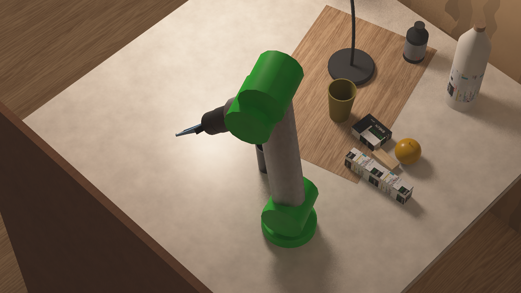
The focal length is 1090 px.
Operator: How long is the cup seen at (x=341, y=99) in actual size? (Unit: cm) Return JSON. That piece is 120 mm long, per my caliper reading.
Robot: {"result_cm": 12}
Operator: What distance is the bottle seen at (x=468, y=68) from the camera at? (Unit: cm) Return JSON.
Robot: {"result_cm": 284}
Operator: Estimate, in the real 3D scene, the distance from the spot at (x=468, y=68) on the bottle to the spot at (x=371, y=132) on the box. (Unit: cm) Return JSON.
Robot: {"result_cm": 31}
